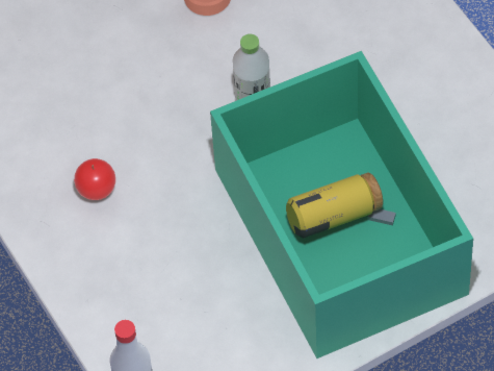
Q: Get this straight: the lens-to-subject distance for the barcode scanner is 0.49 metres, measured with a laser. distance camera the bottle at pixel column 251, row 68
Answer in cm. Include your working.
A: Physical size: about 5.6 cm
Endpoints: (233, 68), (268, 65)
Size in the image = sqrt((268 - 233)^2 + (68 - 65)^2) = 35 px
Focal length: about 2390 px
Distance = focal length * physical size / size in the image = 2390 * 5.6 / 35 = 382.4 cm
